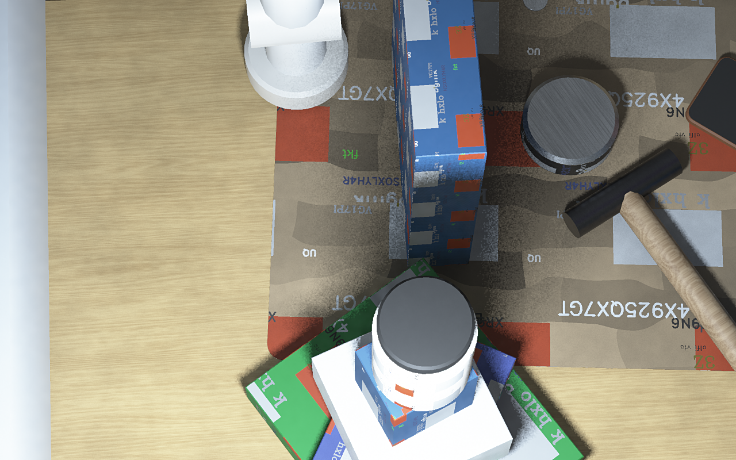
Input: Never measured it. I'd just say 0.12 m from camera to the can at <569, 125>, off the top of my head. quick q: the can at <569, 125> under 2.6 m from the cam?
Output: Yes
